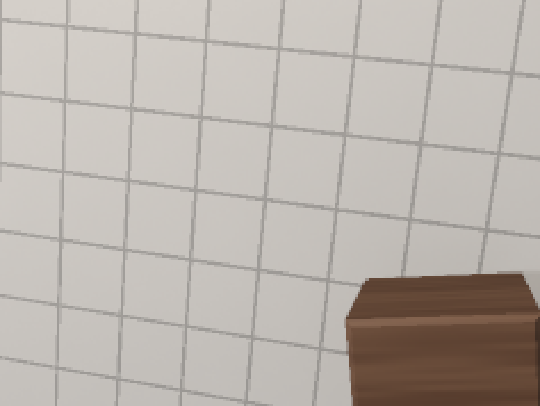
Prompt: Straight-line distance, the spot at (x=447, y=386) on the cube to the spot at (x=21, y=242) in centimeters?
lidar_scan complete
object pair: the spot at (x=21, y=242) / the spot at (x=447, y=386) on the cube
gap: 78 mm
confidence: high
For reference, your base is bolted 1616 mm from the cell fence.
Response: 7.8 cm, as you mentioned.

